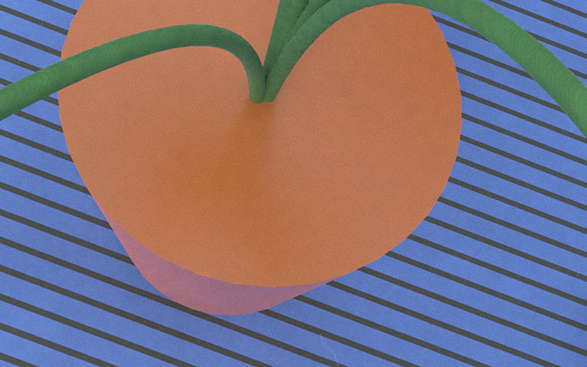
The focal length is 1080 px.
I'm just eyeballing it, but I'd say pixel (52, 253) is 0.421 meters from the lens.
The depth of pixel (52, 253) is 0.33 meters.
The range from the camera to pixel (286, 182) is 0.254 meters.
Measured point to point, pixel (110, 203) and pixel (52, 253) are 0.092 meters apart.
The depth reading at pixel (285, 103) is 0.261 meters.
